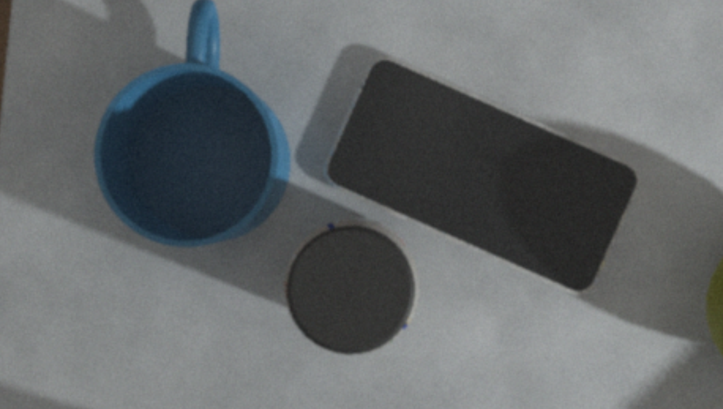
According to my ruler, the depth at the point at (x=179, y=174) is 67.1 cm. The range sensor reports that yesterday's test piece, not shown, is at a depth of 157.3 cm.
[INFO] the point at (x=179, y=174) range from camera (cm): 67.1
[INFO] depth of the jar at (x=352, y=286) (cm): 54.3
